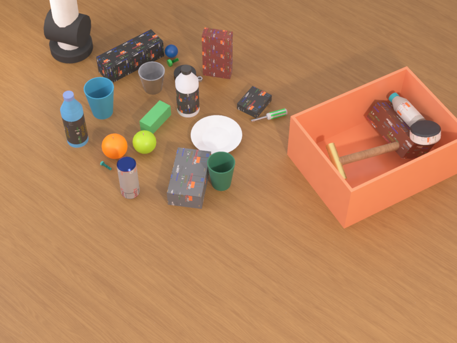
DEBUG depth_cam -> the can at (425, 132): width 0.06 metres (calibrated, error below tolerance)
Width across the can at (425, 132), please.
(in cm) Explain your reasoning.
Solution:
Physical size ≈ 6.0 cm (from the question)
Answer: 6.0 cm
